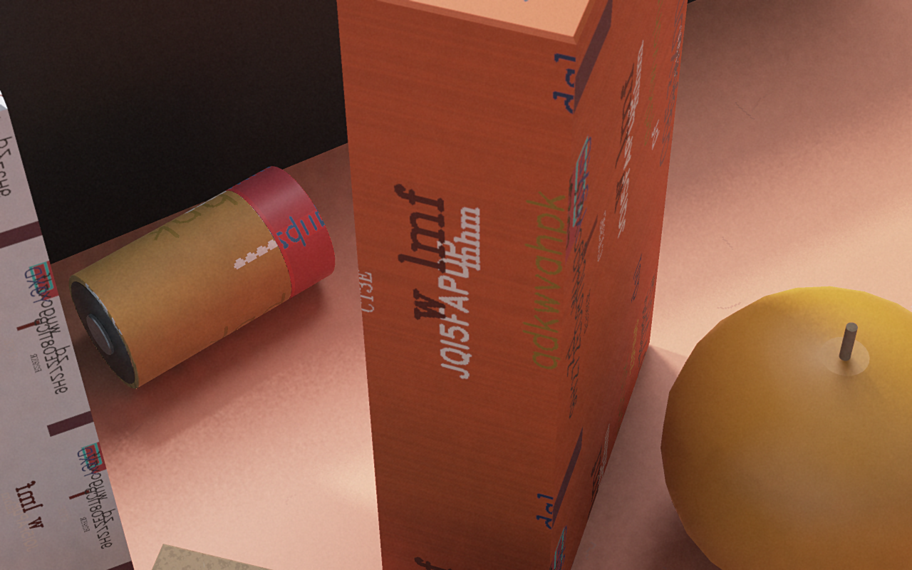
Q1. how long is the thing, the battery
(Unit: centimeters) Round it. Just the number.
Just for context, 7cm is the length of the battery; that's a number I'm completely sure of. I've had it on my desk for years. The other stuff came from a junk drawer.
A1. 7

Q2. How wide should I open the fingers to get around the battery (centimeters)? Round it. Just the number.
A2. 3

